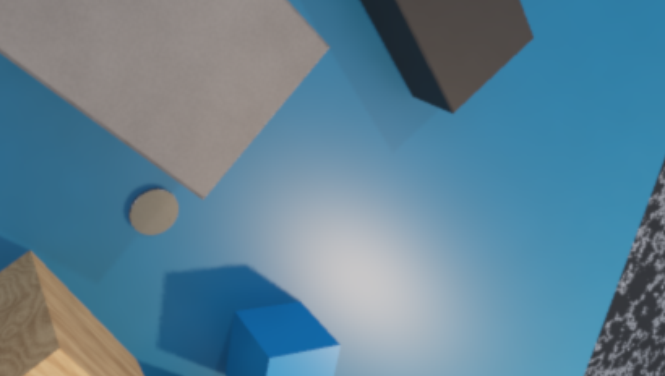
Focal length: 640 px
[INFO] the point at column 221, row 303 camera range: 26.4 centimeters.
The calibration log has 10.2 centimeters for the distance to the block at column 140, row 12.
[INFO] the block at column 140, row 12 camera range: 10.2 centimeters.
